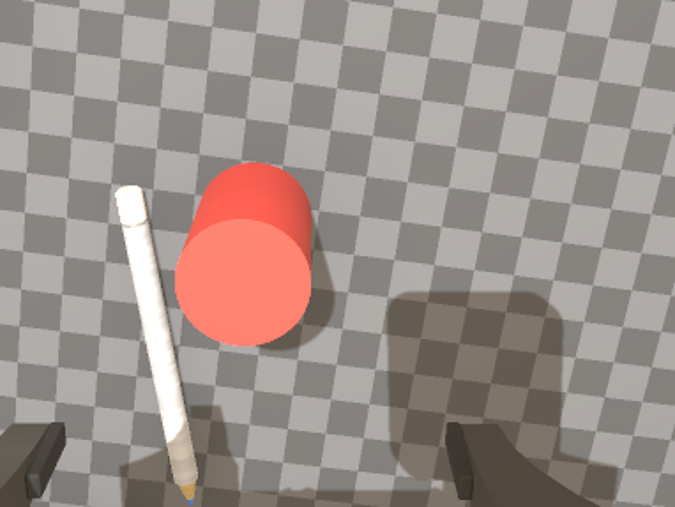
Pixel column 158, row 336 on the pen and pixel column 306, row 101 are 8 centimeters apart.
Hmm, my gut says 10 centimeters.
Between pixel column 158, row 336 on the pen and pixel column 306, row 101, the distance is 8 centimeters.
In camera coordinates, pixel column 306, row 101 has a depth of 29 centimeters.
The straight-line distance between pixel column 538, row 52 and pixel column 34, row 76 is 14 centimeters.
